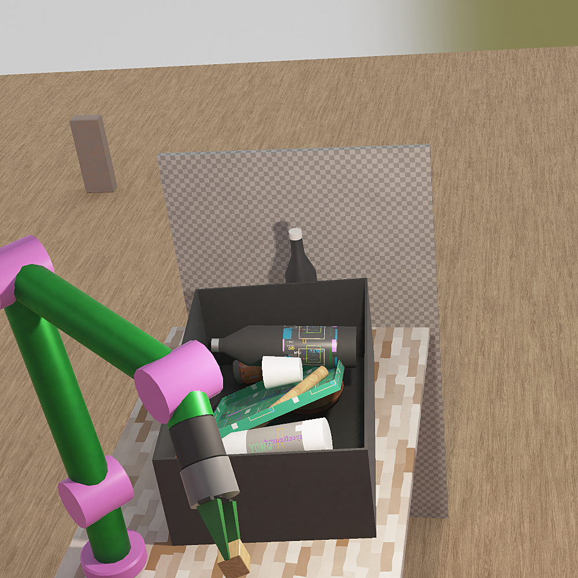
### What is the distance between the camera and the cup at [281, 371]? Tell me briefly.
The distance from the camera to the cup at [281, 371] is 2.21 m.

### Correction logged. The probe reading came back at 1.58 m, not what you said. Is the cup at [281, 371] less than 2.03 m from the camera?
Yes

